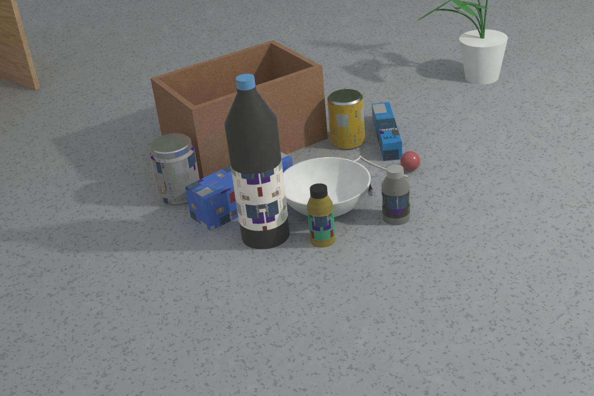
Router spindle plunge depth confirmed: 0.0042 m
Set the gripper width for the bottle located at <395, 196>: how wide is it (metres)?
0.05

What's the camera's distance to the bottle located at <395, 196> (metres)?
1.45

